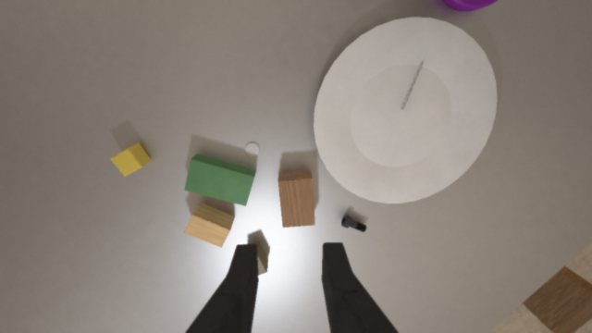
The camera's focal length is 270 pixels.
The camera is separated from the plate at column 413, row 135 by 38 centimetres.
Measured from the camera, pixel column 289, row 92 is 35 centimetres away.
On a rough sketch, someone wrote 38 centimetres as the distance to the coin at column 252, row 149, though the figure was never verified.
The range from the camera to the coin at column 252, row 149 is 37 centimetres.
